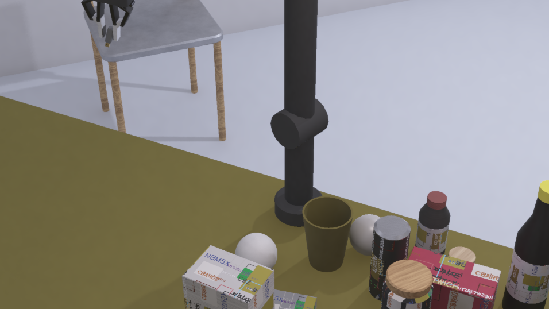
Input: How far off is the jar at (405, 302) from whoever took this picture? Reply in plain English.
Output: The z-distance from the camera to the jar at (405, 302) is 1.046 m.
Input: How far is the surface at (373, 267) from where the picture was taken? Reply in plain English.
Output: The distance from the camera to the surface at (373, 267) is 1.182 m.
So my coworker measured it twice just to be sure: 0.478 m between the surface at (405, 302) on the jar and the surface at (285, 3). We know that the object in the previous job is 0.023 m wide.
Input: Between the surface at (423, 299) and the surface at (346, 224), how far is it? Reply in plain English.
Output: Measured in 3D, the distance from the surface at (346, 224) to the surface at (423, 299) is 0.207 m.
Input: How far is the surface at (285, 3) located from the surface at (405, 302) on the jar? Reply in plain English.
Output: Between the surface at (405, 302) on the jar and the surface at (285, 3), the distance is 0.478 m.
